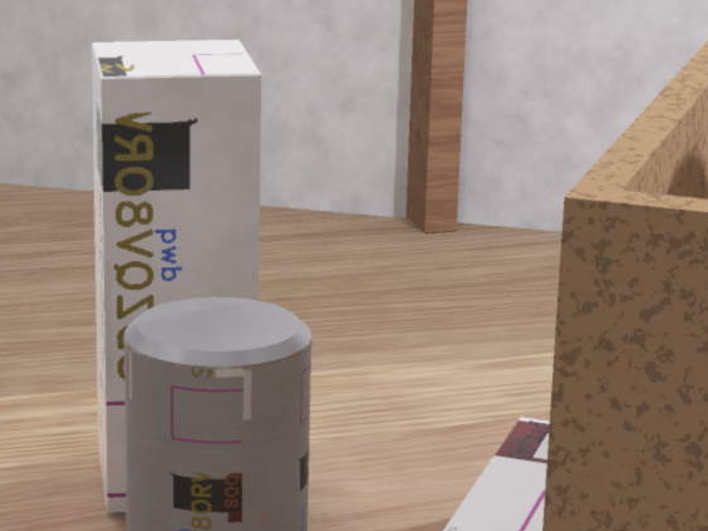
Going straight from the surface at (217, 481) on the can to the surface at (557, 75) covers 2.8 meters.
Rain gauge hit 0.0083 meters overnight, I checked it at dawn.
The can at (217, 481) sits 0.67 meters from the camera.
